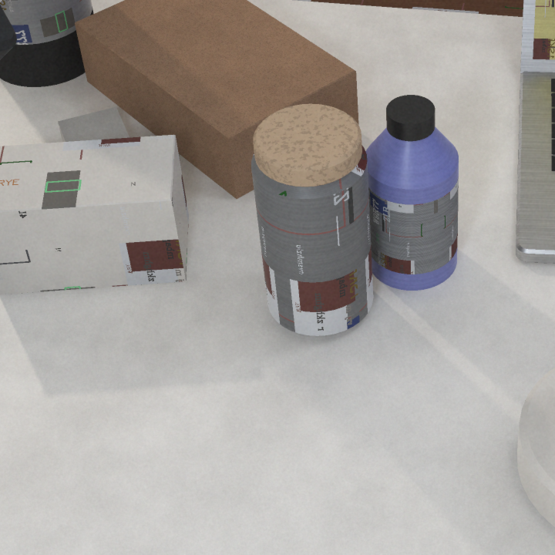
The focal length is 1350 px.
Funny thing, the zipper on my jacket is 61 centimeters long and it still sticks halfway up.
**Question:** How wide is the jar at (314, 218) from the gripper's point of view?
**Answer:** 6.7 centimeters

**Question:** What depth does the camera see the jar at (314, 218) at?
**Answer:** 78.6 centimeters

